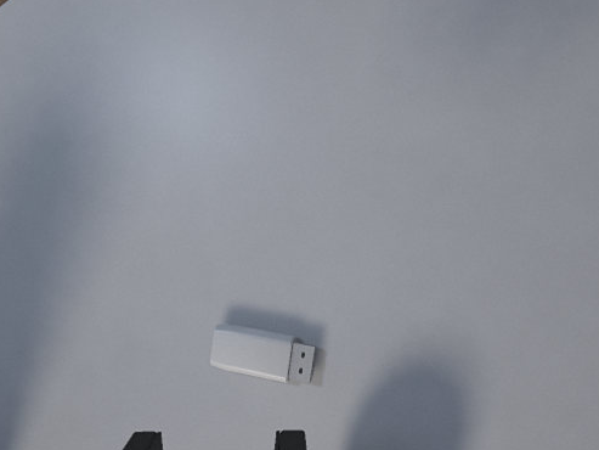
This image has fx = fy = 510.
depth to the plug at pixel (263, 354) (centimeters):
19.7
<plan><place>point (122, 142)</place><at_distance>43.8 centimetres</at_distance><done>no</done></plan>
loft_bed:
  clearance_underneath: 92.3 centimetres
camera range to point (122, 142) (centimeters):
22.5
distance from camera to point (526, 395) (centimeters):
17.9
